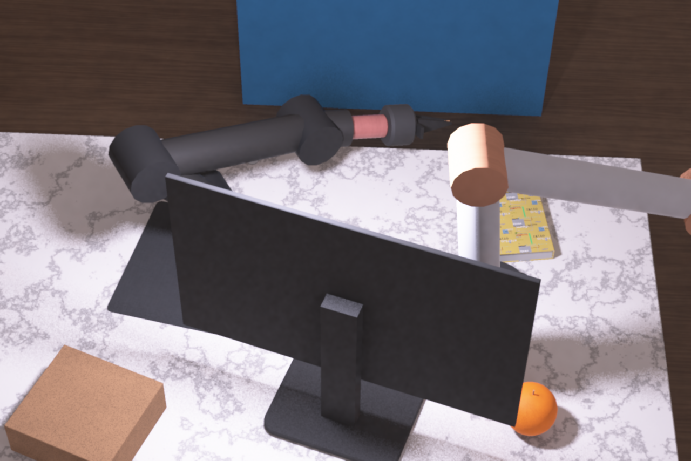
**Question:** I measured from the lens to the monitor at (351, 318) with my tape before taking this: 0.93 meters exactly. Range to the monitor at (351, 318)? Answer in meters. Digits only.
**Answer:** 0.93

